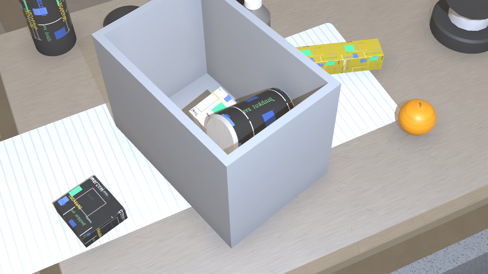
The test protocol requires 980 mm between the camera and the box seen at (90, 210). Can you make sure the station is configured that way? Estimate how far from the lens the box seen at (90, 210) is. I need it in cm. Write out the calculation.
Actual size ≈ 7.7 cm
Edge pixels: (69, 226), (112, 194)
Apparent size = √((112 - 69)² + (226 - 194)²) = 54 px
Focal length ≈ 680 px
Depth = focal length · actual size / apparent size = 680 · 7.7 / 54 = 97.0 cm
